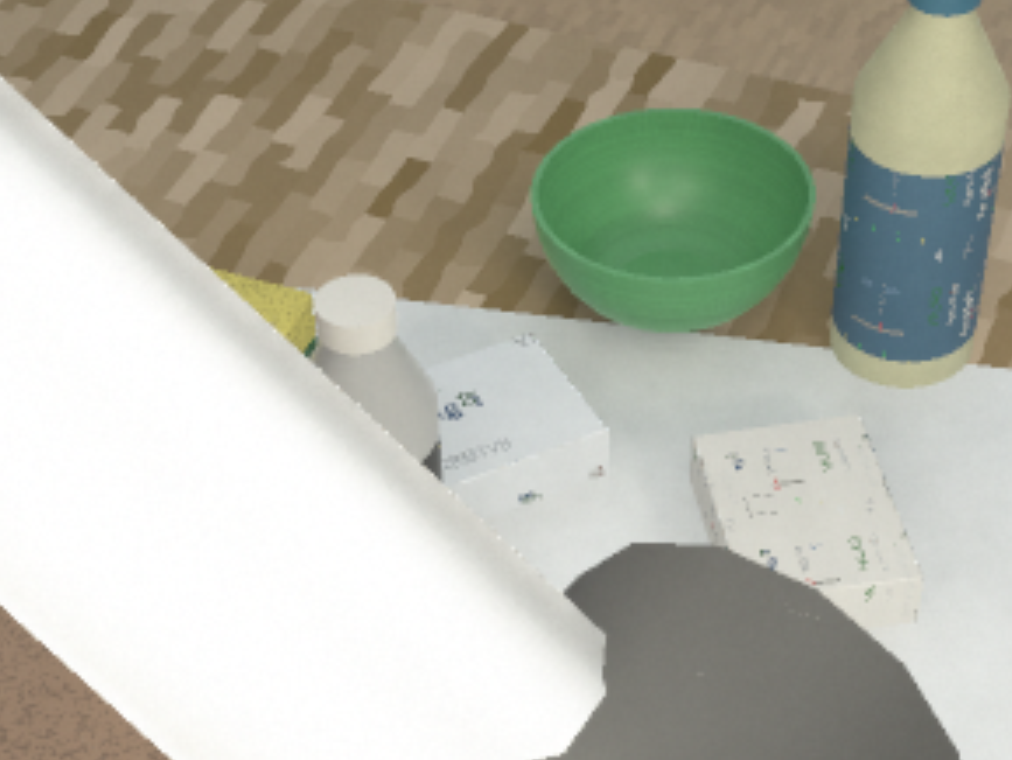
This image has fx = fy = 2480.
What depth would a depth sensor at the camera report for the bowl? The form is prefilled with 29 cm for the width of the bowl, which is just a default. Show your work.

Actual size: about 12.4 cm
Endpoints: (537, 220), (810, 220)
Apparent size = 810 - 537 = 273 px
Depth = focal length * actual size / apparent size = 2480 * 12.4 / 273 = 112.6 cm
